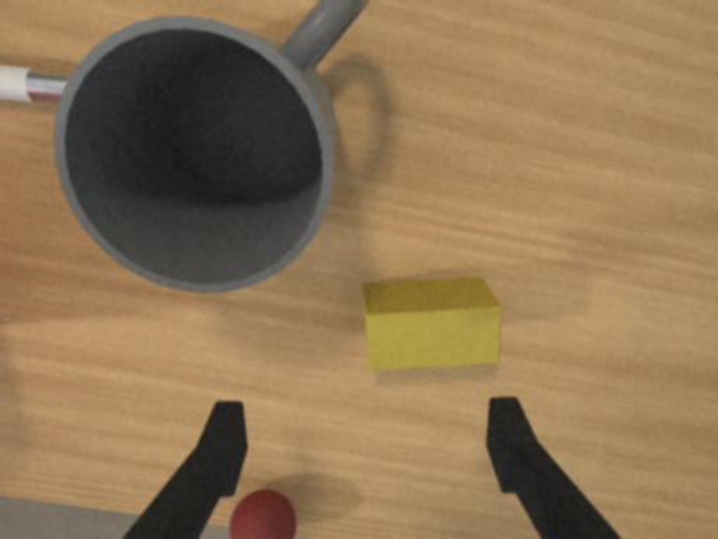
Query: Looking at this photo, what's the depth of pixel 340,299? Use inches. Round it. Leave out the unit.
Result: 11
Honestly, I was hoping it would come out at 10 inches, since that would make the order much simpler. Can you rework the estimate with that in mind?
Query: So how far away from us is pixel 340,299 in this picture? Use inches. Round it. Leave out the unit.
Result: 11
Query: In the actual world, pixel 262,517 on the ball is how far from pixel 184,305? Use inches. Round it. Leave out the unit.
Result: 5
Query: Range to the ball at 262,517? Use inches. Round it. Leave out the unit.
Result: 12
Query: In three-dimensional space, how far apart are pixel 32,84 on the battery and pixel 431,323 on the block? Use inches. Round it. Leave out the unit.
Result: 8
